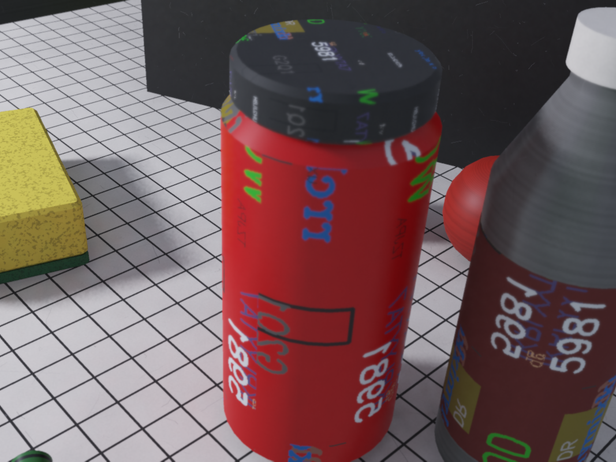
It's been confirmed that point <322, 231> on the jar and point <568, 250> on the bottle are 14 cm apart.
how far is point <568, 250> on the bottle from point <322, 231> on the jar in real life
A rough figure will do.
14 cm
